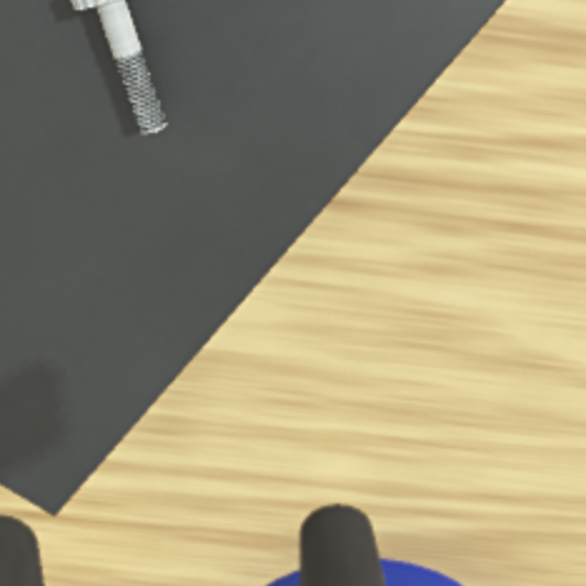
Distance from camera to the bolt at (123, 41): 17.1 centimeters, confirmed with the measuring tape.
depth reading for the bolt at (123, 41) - 17.1 centimeters
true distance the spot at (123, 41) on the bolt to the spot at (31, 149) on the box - 3.5 centimeters
